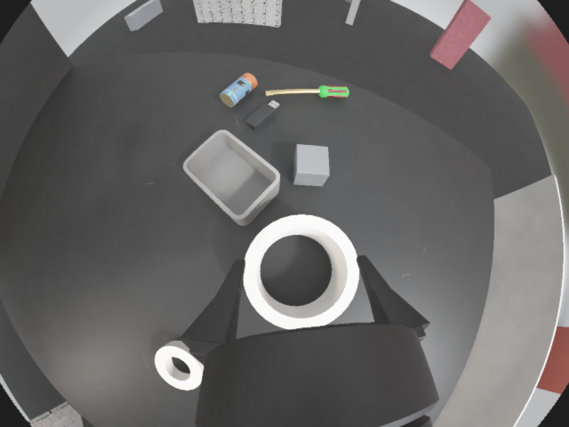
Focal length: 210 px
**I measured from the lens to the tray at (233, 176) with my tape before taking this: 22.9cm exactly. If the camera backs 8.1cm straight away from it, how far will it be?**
31cm

